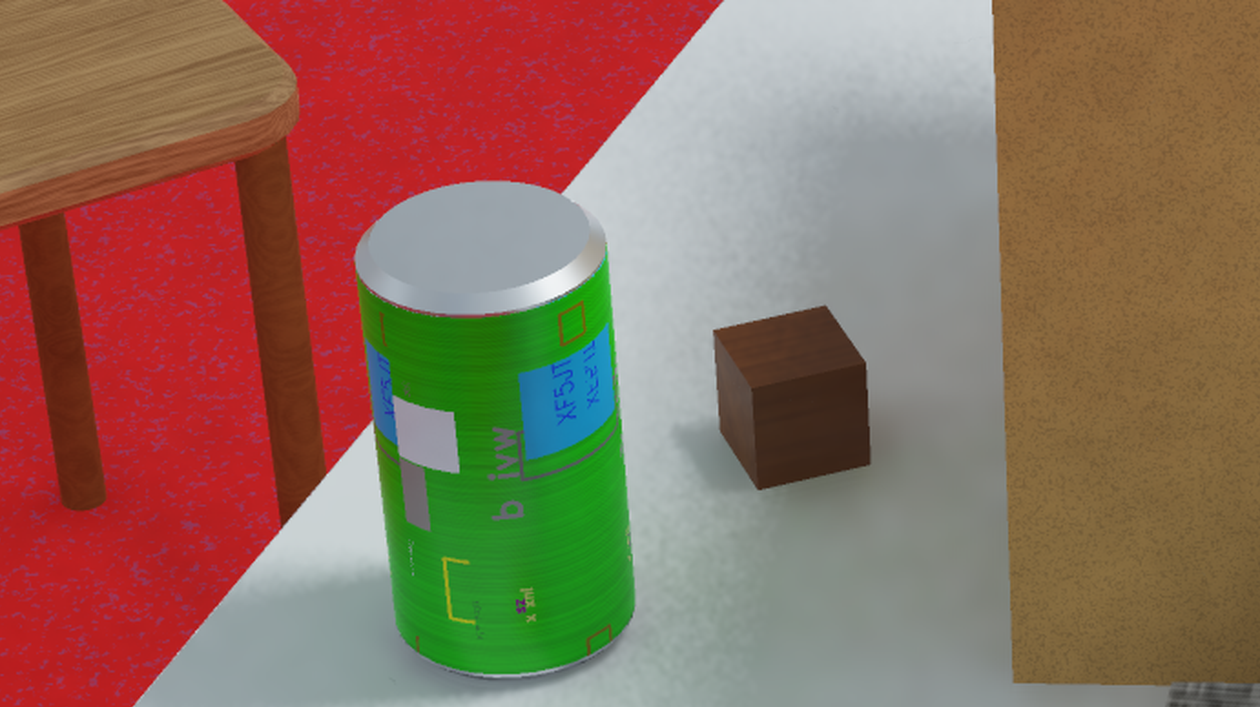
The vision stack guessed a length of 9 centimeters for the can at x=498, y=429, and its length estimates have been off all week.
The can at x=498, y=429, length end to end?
~13 centimeters.

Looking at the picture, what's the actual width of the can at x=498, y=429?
~6 centimeters.

